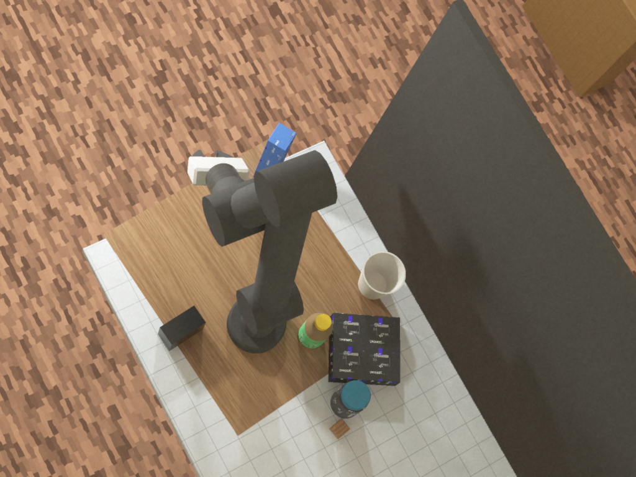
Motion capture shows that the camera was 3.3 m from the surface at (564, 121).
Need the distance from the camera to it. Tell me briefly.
Depth: 3.3 m.

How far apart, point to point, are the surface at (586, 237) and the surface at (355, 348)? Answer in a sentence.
It comes to 0.52 m.

